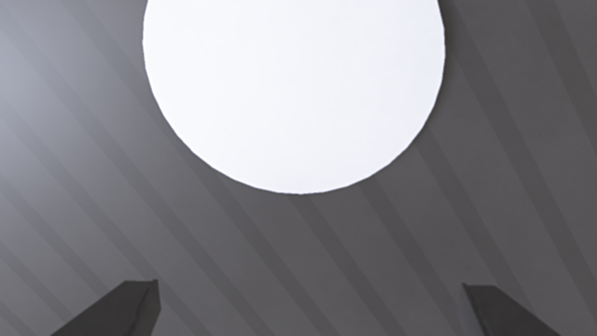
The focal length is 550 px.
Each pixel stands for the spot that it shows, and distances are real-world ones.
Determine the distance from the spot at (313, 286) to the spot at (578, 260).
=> Approximately 10.6 centimeters.
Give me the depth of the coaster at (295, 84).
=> It's about 19.1 centimeters away.
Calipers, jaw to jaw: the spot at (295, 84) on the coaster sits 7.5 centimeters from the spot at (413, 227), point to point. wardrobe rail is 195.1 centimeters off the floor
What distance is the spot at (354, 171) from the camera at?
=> Depth: 20.4 centimeters.
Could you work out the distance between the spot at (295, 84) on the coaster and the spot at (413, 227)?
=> Straight line: 7.5 centimeters.
